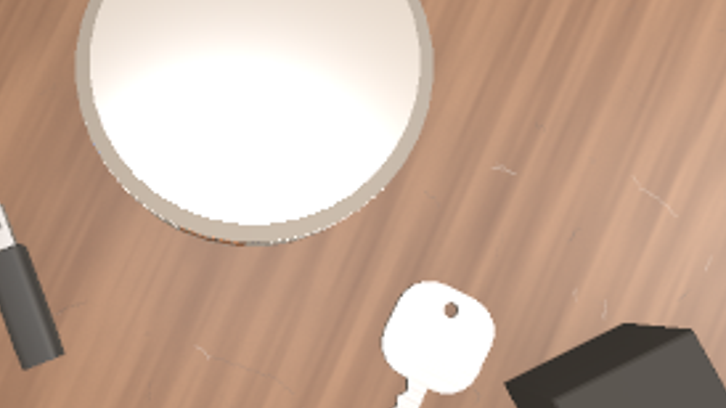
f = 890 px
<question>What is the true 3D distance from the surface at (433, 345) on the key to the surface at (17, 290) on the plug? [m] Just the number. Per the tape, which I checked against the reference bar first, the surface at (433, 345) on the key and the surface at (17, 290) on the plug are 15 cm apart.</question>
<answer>0.15</answer>
